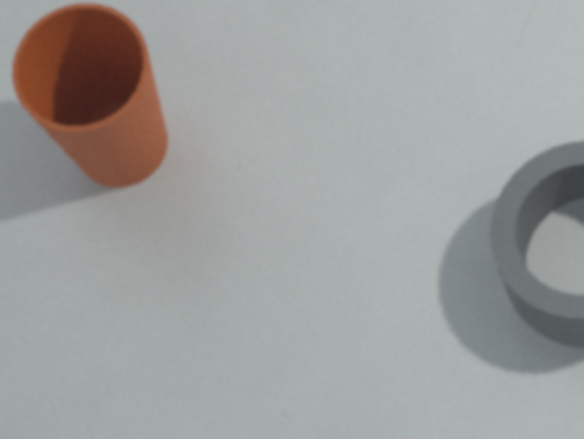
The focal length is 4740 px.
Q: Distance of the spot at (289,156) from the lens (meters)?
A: About 2.67 meters.
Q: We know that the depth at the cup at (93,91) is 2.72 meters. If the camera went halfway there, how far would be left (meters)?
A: 1.36 meters.
